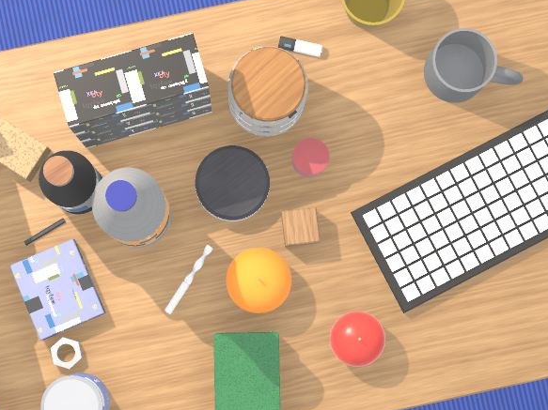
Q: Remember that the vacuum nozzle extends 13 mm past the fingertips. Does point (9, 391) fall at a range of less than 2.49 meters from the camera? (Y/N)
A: Y
